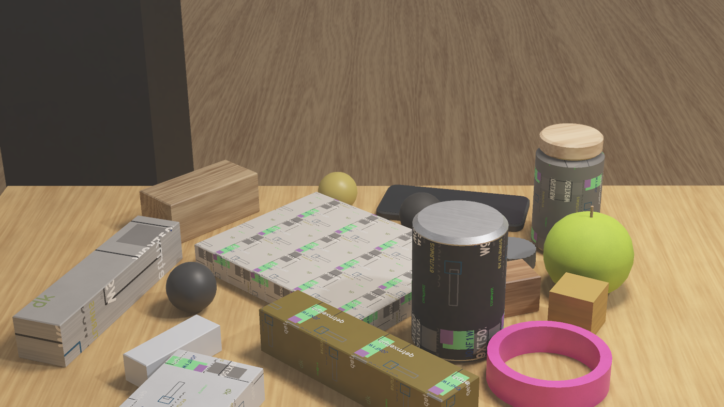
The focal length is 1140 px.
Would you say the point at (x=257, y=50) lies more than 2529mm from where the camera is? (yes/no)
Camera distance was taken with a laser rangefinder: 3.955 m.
Yes.
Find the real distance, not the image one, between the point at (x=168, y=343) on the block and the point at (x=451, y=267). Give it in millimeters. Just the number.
226
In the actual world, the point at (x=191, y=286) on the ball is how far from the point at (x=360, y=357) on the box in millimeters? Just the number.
187
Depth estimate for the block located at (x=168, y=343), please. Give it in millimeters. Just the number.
881
